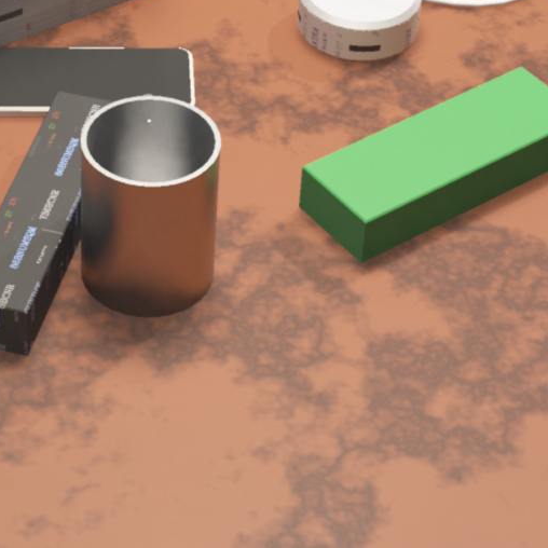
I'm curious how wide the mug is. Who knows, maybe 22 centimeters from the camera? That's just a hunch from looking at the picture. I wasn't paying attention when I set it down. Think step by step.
Depth: about 129.9 cm
Edges: (81, 205), (217, 205)
Apparent size = 217 - 81 = 136 px
Focal length: about 2210 px
Physical size = depth * apparent size / focal length = 129.9 * 136 / 2210 = 8.0 cm
